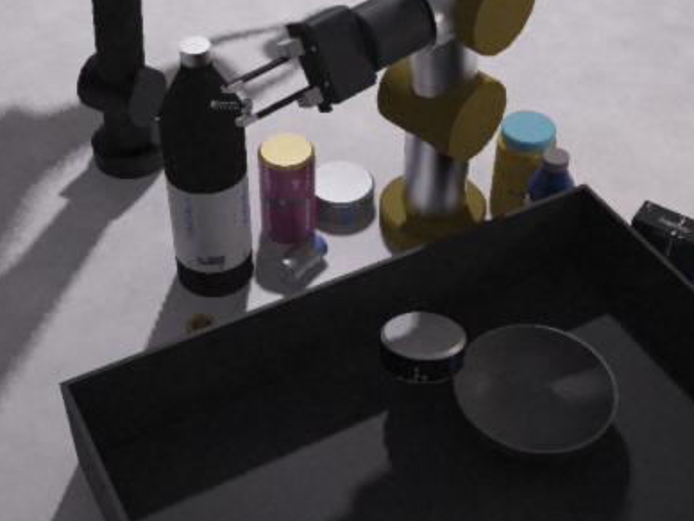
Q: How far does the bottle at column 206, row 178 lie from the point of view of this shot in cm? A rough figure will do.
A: 116 cm
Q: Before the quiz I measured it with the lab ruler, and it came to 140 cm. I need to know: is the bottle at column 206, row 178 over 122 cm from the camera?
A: yep
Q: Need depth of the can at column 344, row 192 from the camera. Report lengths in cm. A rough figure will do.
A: 164 cm
